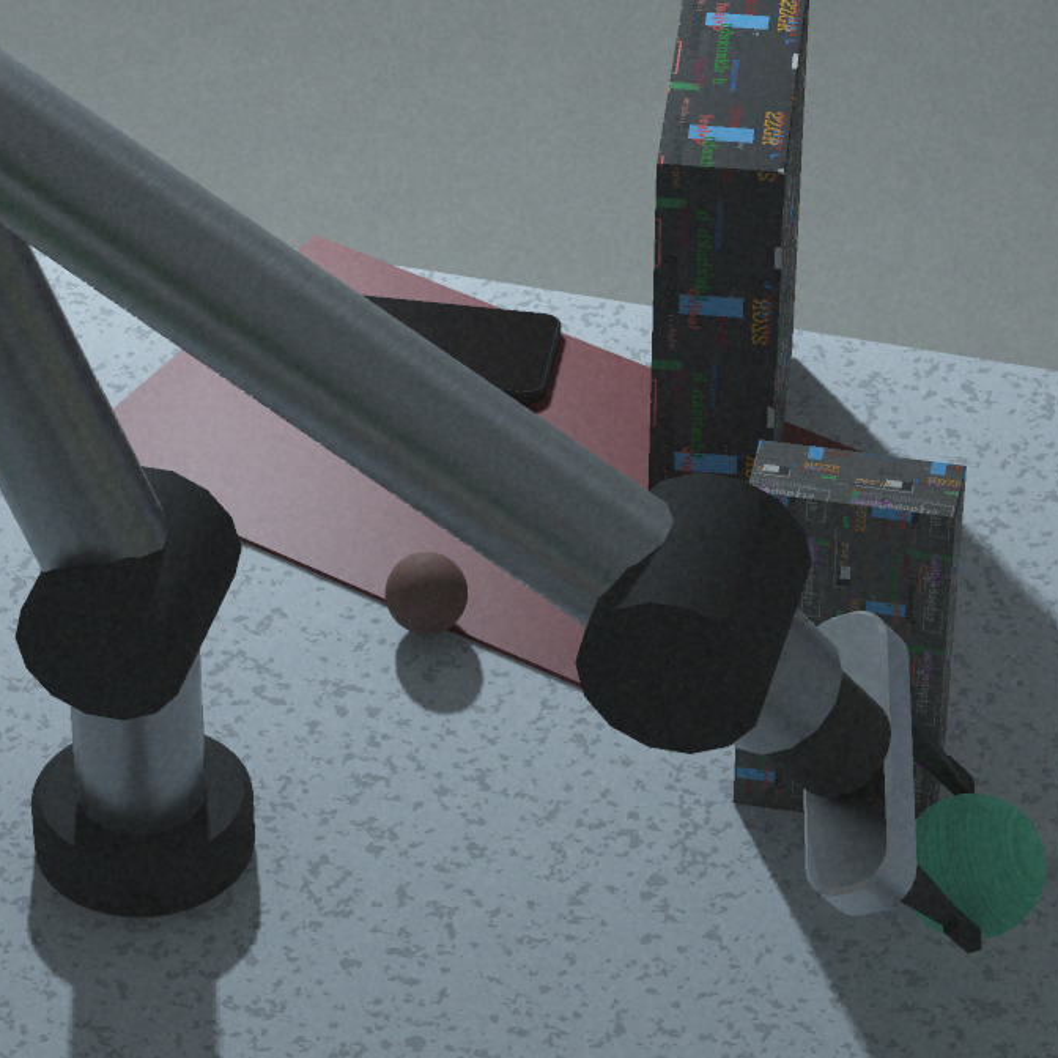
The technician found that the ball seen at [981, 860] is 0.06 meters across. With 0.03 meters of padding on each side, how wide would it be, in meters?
0.12 meters

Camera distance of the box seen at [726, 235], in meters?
about 2.32 meters

